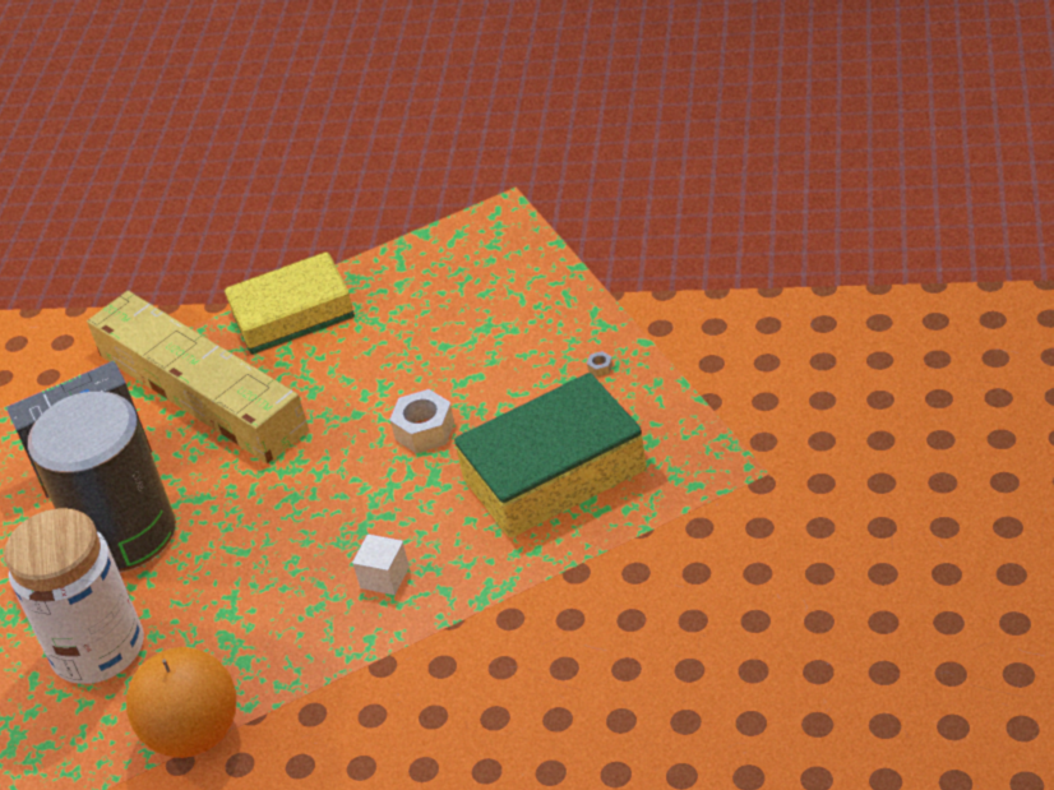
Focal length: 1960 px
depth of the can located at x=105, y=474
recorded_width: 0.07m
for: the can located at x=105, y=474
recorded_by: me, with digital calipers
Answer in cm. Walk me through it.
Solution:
Actual size = 7.0 cm (your figure)
Edge pixels: (52, 503), (153, 460)
Size in pixels = sqrt((153 - 52)^2 + (503 - 460)^2) = 110 px
Distance = focal length * actual size / size in pixels = 1960 * 7.0 / 110 = 124.7 cm
